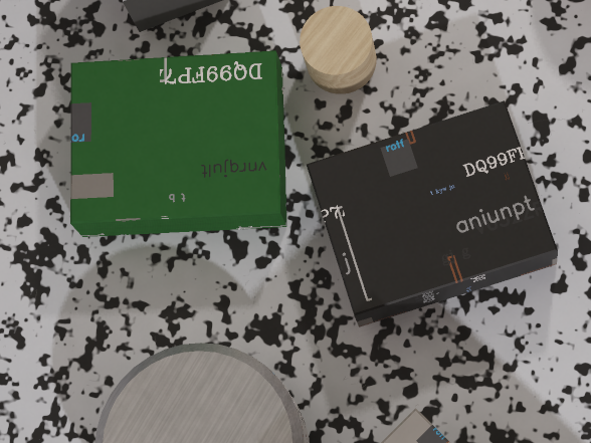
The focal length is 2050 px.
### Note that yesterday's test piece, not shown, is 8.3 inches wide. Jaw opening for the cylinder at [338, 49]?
1.2 inches.

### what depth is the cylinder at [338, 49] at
34 inches.

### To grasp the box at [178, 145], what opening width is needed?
3.6 inches.

